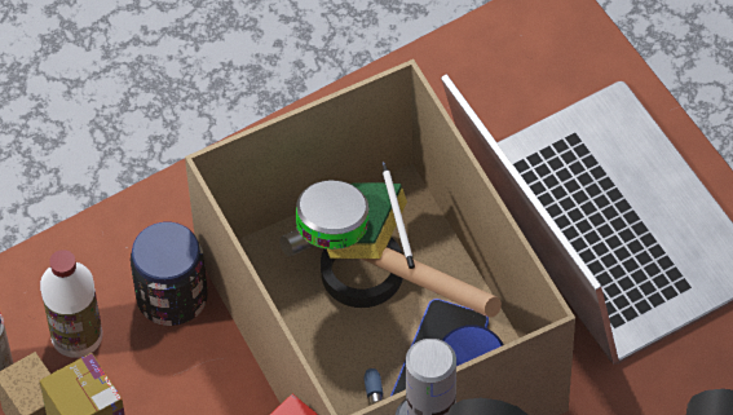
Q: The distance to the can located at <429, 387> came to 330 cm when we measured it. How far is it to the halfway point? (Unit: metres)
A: 1.65m
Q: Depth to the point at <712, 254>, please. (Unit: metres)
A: 3.86m
